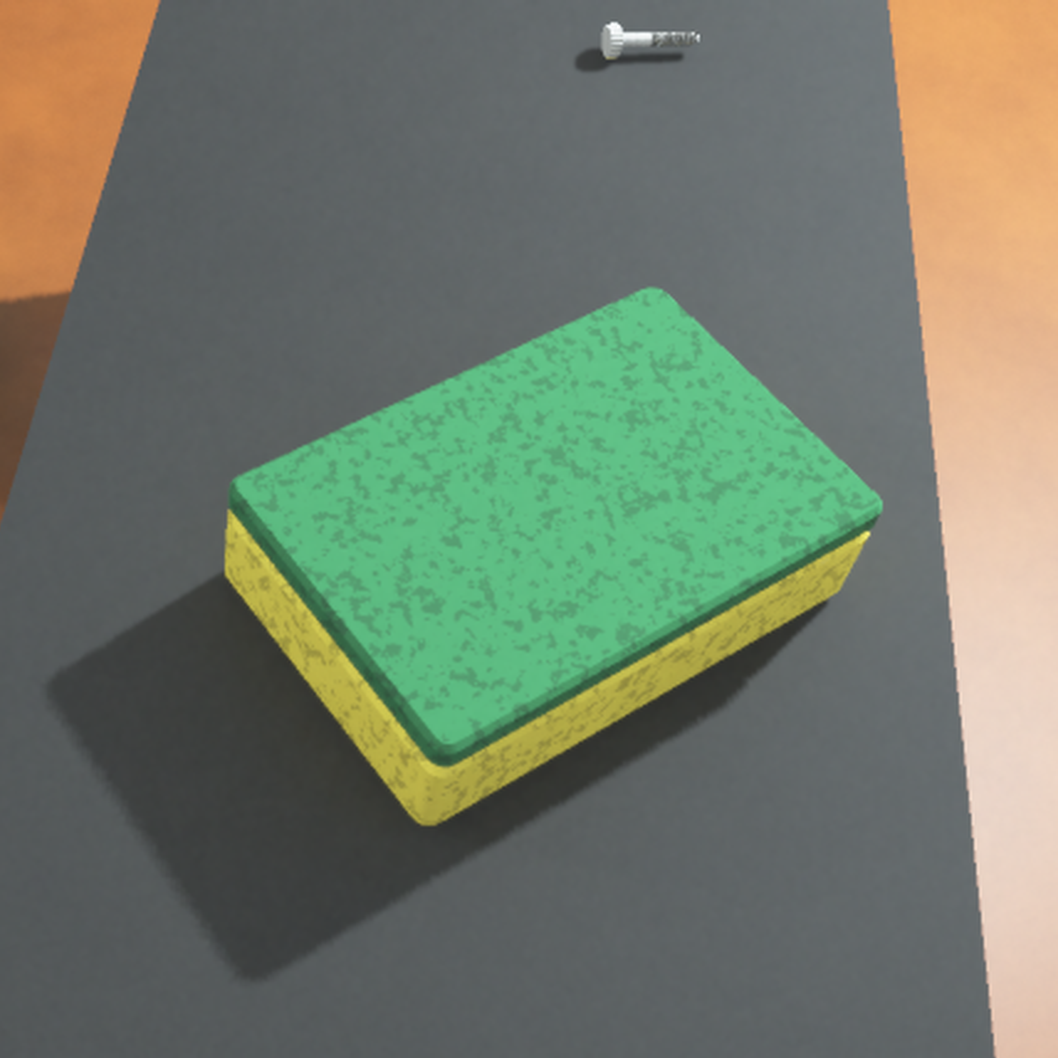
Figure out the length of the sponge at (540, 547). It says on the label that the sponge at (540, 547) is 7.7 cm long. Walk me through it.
Real size ≈ 7.7 cm, as given
There's nothing to calculate: the length is 7.7 cm.
